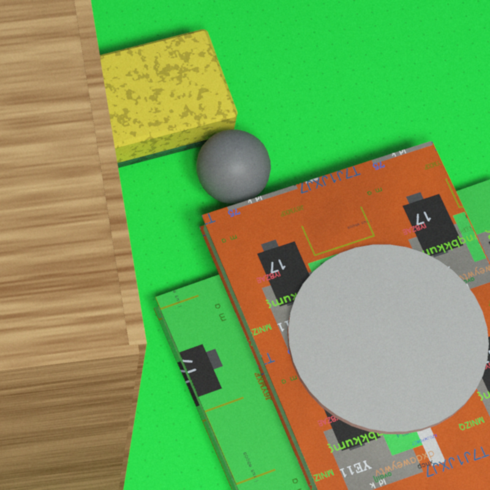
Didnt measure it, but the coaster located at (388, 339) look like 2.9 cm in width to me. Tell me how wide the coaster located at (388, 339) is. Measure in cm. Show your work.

Depth ~ 112.5 cm
Edges: (297, 294), (478, 384)
Apparent size = sqrt((478 - 297)**2 + (384 - 294)**2) = 202 px
Focal length ~ 2210 px
Real size = depth * apparent size / focal length = 112.5 * 202 / 2210 = 10.3 cm
